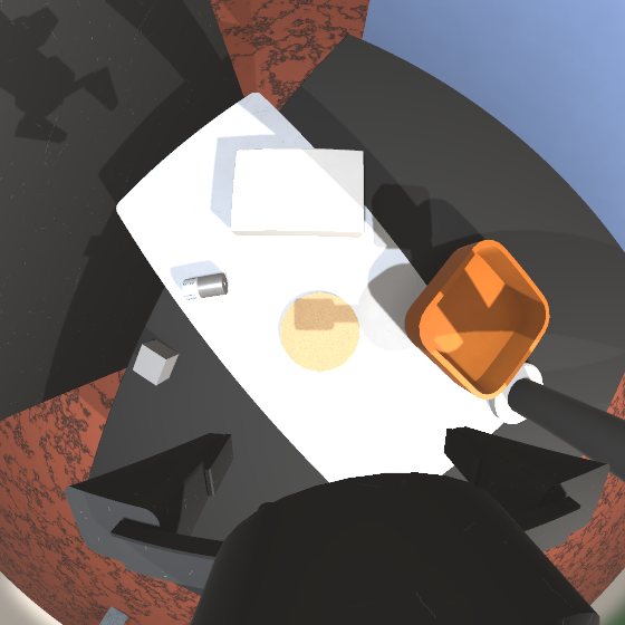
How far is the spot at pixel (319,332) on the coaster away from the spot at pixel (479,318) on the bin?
about 21cm
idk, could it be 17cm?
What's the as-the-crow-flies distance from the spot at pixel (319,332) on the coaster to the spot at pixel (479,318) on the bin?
about 21cm
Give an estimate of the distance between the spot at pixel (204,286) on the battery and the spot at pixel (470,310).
about 33cm
